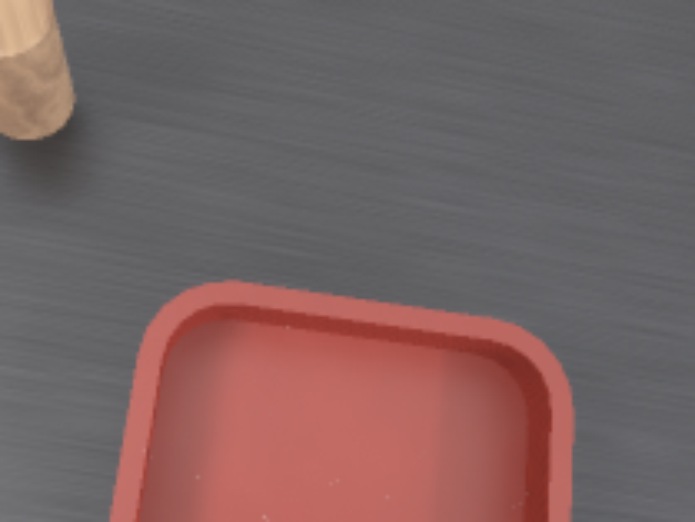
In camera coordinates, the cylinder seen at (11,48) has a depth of 22.7 centimeters.
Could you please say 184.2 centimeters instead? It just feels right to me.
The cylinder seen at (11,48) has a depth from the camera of 22.7 centimeters.
